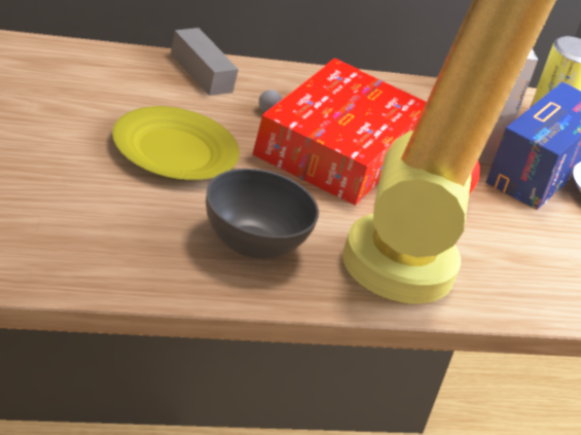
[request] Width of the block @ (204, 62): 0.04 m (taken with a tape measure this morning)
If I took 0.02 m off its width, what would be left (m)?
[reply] 0.02 m
